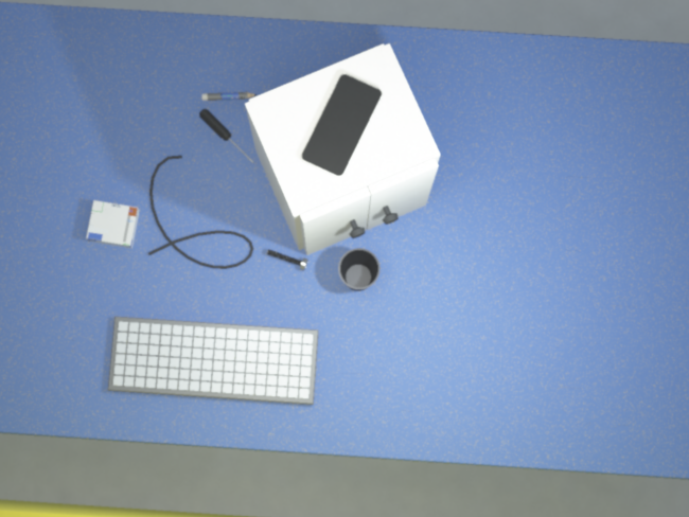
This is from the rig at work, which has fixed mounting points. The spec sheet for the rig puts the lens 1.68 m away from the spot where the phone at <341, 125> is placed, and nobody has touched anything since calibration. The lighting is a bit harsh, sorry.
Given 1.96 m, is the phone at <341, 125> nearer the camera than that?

yes

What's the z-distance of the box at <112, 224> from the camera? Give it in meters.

1.88 m

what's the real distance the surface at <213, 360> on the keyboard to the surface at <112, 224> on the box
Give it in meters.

0.23 m

